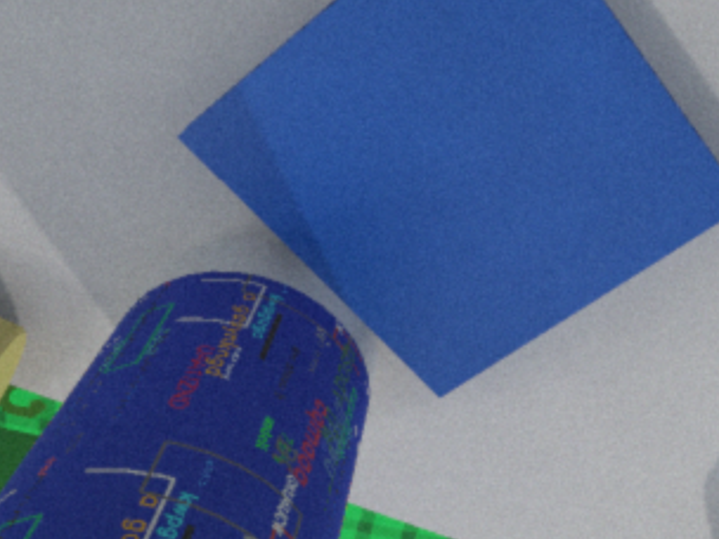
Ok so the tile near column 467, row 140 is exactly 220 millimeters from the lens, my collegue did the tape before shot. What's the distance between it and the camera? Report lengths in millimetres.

220

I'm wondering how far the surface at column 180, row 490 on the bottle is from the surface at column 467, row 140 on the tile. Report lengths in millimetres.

105

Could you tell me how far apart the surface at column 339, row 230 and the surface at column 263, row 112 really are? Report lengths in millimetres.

36

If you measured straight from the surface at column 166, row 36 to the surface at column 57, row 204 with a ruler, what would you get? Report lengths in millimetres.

59

